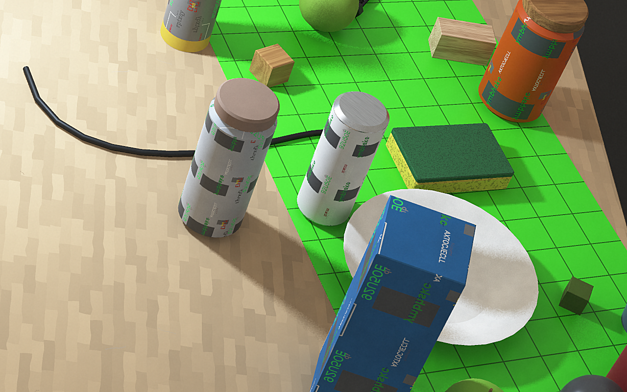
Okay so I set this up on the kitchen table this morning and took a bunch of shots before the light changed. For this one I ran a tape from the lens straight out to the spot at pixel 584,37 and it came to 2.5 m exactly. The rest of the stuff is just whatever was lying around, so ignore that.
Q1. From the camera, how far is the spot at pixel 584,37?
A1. 2.5 m

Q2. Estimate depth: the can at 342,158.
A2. 1.13 m

